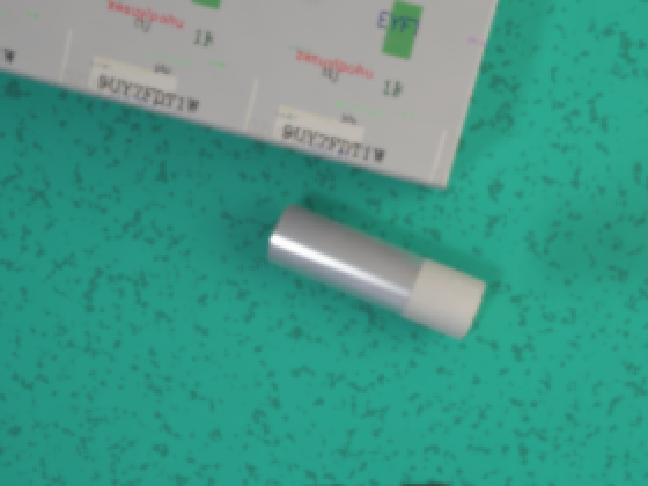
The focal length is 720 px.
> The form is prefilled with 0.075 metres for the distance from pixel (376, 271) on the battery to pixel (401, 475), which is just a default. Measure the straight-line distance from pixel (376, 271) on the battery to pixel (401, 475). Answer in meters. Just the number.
0.08
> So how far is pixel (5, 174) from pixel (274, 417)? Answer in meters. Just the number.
0.128
